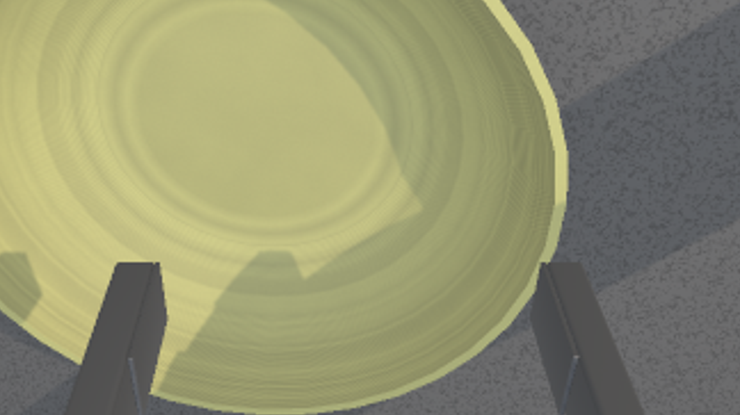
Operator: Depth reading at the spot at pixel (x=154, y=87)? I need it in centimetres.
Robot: Maybe 23.6 centimeters.
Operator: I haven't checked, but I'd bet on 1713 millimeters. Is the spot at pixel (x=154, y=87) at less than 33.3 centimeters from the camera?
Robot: Yes.
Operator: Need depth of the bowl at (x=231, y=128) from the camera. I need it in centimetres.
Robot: 24.3 centimeters or so.
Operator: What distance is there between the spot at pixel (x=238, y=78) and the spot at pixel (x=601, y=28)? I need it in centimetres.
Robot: Estimated: 10.8 centimeters.
